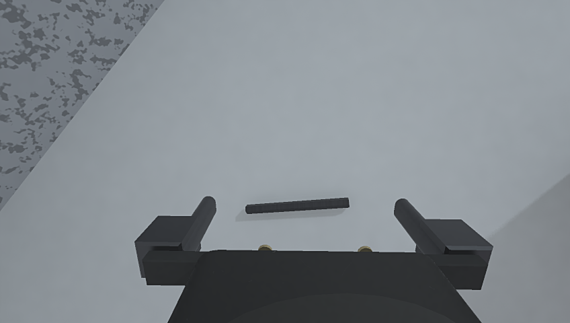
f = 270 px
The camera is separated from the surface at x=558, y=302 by 16.1 cm.
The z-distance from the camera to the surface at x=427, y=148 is 20.3 cm.
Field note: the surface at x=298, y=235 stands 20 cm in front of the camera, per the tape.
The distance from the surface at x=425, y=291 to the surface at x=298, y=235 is 13.7 cm.
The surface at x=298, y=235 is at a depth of 20 cm.
